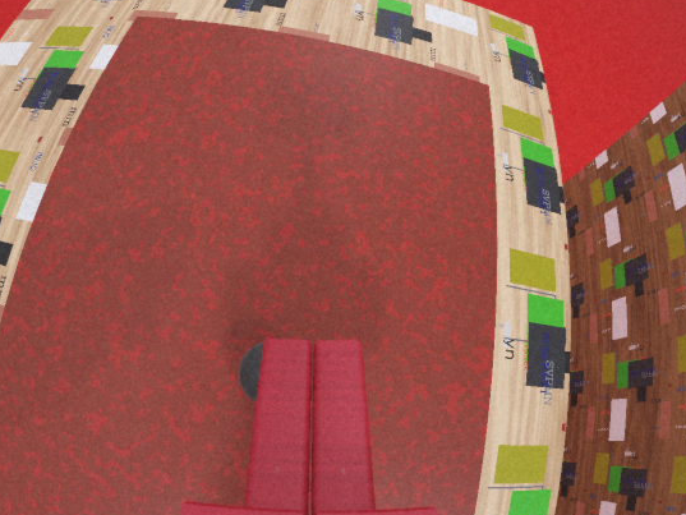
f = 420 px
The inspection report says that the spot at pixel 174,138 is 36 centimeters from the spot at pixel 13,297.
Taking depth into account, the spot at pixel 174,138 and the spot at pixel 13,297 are 36 centimeters apart.
